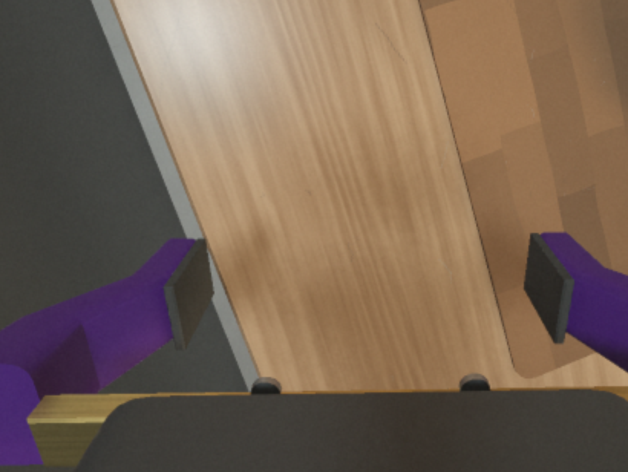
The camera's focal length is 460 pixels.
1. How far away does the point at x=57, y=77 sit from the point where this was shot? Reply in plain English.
The point at x=57, y=77 sits about 682 mm away.
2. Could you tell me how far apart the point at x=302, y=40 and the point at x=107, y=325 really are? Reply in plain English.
roughly 144 mm
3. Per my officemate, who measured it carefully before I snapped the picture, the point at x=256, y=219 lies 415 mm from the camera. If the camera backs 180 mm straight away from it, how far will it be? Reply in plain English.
It works out to 595 mm.
